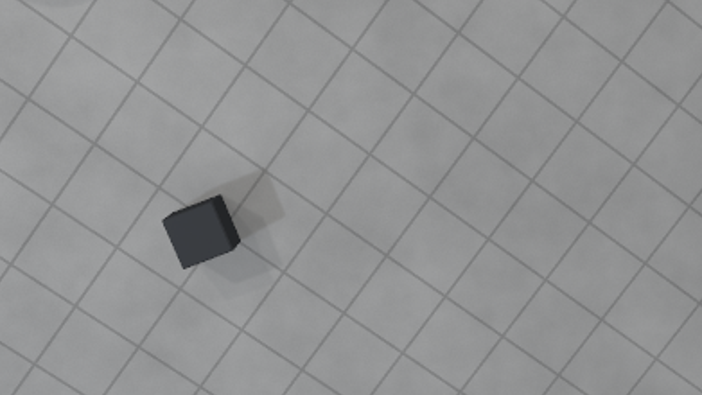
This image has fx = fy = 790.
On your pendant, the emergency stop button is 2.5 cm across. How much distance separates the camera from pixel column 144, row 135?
Roughly 42.8 cm.
